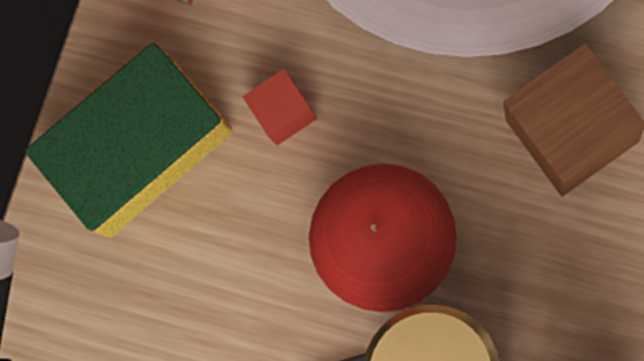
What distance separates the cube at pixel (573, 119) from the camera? Approx. 30.4 inches
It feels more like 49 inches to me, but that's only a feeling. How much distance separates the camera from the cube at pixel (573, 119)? Approx. 30.4 inches
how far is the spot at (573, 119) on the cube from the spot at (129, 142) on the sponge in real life Approx. 9.7 inches
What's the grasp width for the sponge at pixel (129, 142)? Approx. 3.7 inches
